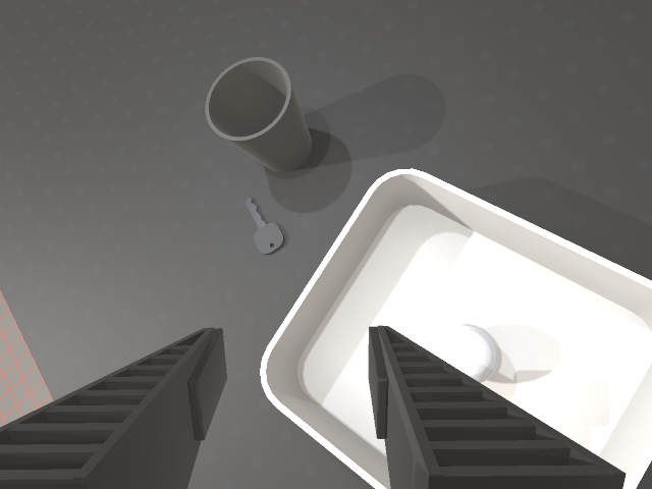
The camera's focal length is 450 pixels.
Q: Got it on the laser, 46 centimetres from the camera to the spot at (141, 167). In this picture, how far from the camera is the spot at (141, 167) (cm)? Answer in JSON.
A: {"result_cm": 46}
